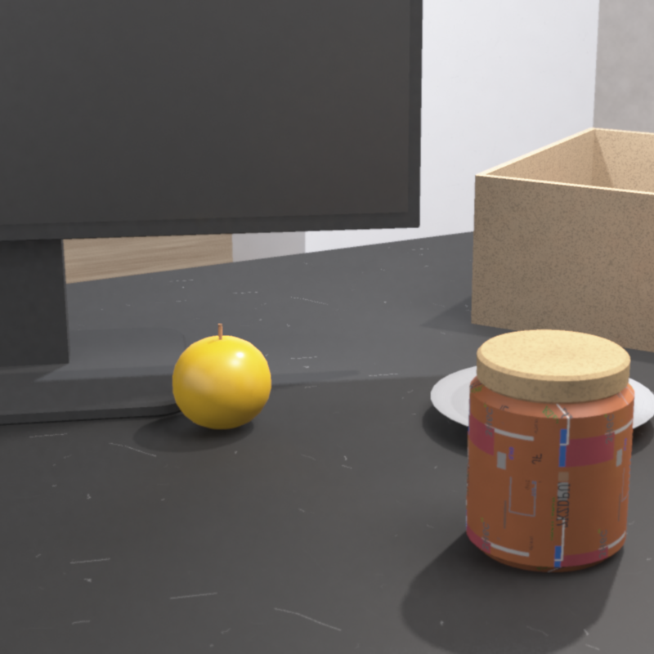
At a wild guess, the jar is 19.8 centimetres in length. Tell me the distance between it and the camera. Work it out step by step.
True span ≈ 12.6 cm
Opposite edges: (545, 571), (554, 330)
Span in the image = √((554 - 545)² + (571 - 330)²) = 241 px
Focal length ≈ 1410 px
Depth = focal length · true span / span in the image = 1410 · 12.6 / 241 = 73.7 cm
